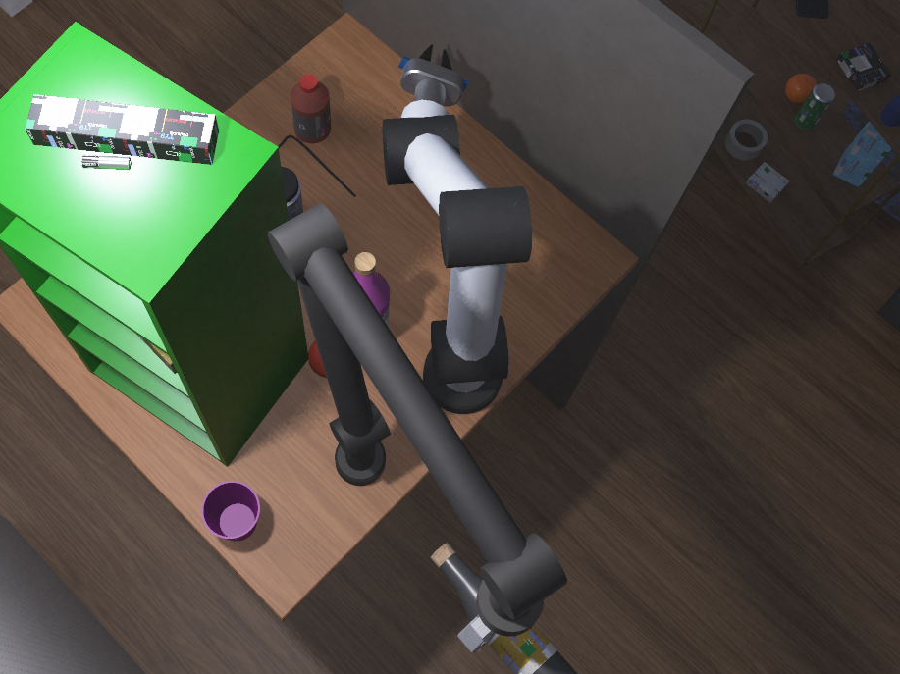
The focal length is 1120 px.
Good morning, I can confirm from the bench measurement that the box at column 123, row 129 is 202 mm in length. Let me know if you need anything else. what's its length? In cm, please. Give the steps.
Real span = 20.2 cm (from the question)
Answer: 20.2 cm
